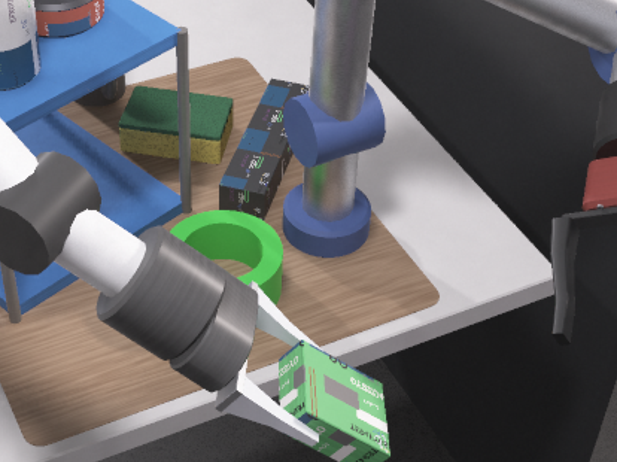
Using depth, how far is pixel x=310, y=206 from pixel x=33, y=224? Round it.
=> 18 inches
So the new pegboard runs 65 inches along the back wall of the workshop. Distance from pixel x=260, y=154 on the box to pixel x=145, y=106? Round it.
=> 6 inches
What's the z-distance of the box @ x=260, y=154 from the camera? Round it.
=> 50 inches
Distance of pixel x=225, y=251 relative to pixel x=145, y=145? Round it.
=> 7 inches
